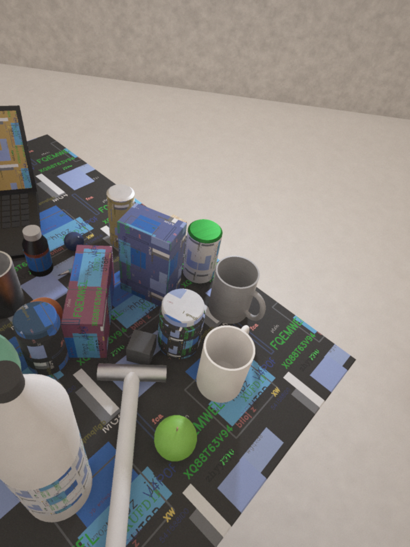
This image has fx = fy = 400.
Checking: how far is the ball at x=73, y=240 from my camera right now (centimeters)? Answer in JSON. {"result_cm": 81.1}
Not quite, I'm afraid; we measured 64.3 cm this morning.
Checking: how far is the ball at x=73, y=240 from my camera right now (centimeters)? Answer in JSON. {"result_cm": 64.3}
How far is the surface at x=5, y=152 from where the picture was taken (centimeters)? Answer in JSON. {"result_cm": 69.2}
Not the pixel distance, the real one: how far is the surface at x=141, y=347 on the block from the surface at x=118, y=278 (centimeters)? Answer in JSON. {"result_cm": 15.4}
